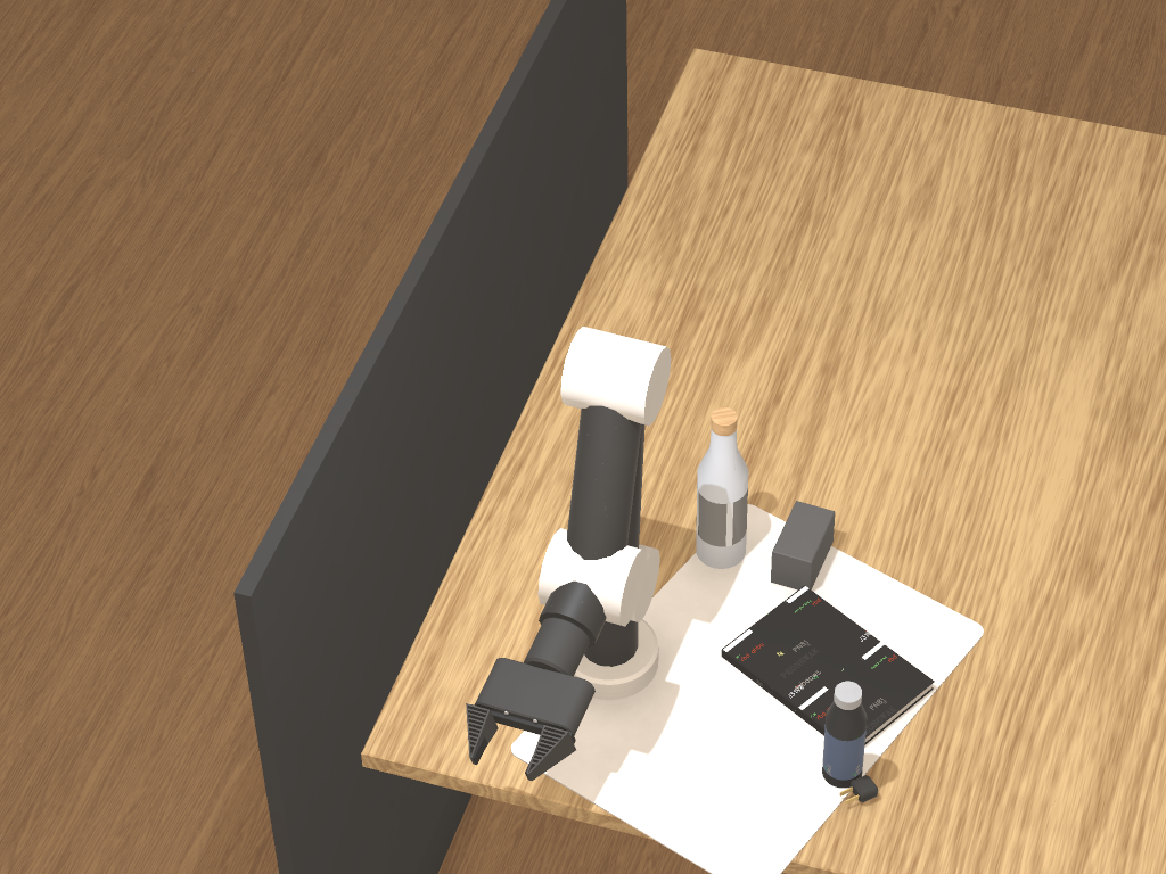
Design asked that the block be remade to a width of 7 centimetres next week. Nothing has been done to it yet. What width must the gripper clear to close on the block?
6 centimetres
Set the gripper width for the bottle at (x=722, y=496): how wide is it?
6 centimetres
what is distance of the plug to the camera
318 centimetres
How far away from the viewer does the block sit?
338 centimetres
